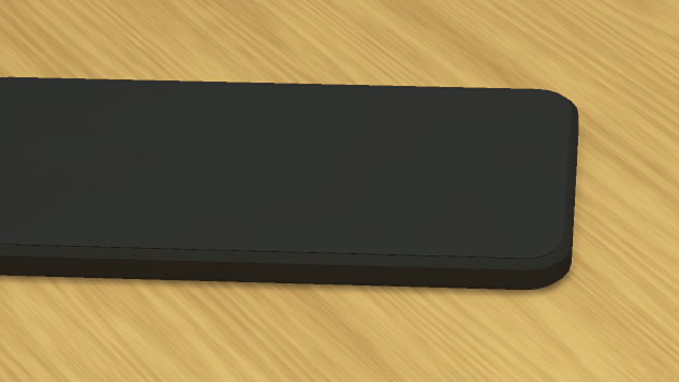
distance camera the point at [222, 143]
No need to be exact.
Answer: roughly 70 centimetres
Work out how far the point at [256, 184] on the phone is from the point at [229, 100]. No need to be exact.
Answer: roughly 3 centimetres
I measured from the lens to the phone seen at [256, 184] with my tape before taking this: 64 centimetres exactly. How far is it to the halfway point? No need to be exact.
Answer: 32 centimetres
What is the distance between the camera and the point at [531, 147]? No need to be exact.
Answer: roughly 65 centimetres
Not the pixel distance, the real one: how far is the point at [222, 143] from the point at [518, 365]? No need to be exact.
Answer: roughly 9 centimetres
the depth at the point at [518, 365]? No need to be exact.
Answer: roughly 60 centimetres
